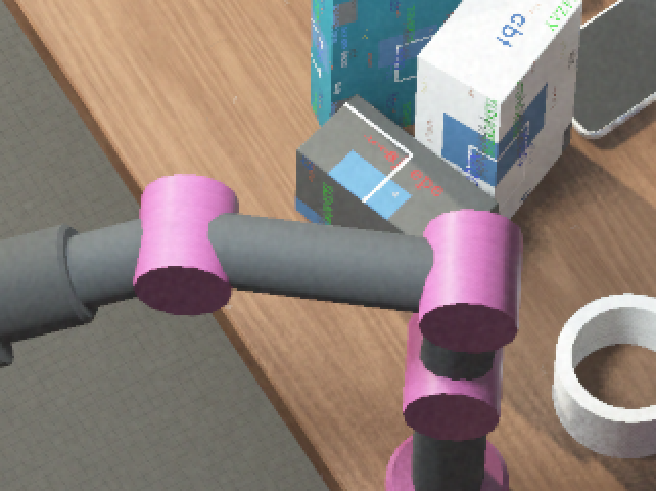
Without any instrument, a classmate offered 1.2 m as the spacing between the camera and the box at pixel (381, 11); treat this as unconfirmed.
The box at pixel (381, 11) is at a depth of 3.91 m.
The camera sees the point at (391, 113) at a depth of 4.02 m.
